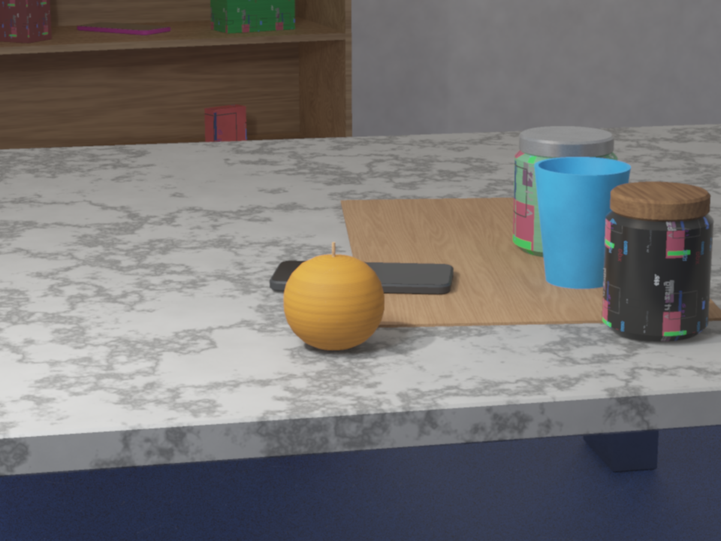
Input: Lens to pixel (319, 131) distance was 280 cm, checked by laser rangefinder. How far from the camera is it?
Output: The z-distance from the camera to pixel (319, 131) is 280 cm.
